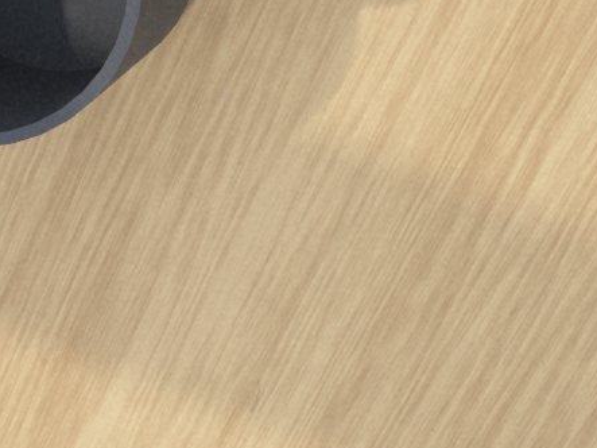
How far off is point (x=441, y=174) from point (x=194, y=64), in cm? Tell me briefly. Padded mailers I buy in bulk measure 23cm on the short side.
Straight-line distance, point (x=194, y=64) to point (x=441, y=174): 9cm.
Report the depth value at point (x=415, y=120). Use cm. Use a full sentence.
The range from the camera to point (x=415, y=120) is 30cm.
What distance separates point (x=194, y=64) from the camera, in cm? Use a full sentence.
The z-distance from the camera to point (x=194, y=64) is 30cm.
